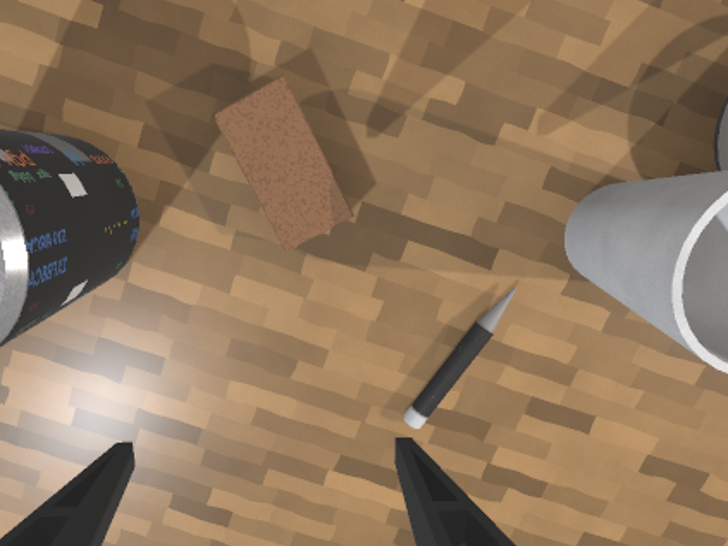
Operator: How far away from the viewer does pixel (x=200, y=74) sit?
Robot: about 228 millimeters
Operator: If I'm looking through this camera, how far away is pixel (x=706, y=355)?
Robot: about 181 millimeters
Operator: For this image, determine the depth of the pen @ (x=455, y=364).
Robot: about 261 millimeters
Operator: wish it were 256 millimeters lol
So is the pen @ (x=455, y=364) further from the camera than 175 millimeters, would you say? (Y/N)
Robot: Y
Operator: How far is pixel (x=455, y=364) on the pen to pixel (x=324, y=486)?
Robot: about 99 millimeters
